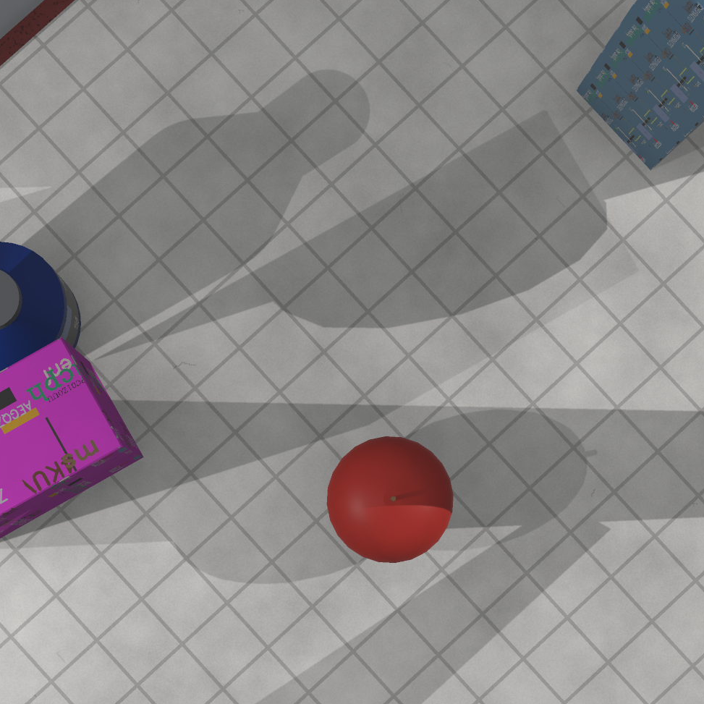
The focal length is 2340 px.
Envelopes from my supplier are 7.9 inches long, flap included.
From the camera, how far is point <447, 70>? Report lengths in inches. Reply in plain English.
Point <447, 70> is at a depth of 51.5 inches.
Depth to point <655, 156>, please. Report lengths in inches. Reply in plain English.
The z-distance from the camera to point <655, 156> is 50.1 inches.
